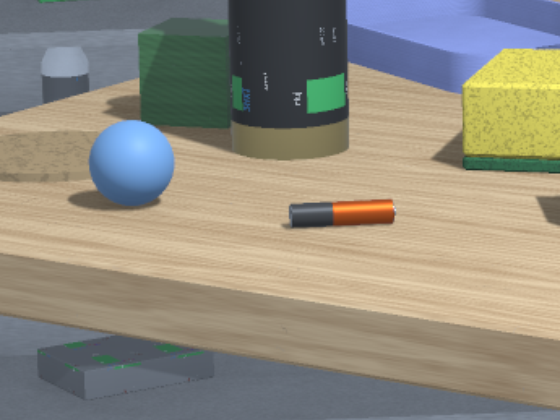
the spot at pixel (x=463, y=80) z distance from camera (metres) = 1.73
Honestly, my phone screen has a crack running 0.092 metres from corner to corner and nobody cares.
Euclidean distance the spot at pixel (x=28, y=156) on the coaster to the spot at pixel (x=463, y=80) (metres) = 0.25
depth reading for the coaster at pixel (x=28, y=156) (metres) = 1.6
